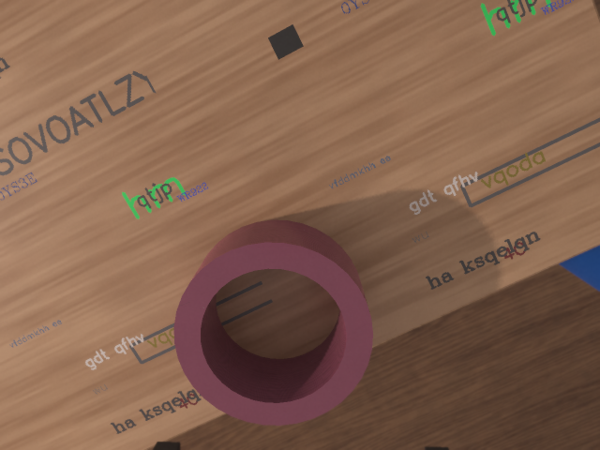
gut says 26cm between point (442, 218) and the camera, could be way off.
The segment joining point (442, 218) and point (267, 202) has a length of 10.2cm.
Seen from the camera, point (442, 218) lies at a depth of 30.2cm.
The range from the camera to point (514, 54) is 28cm.
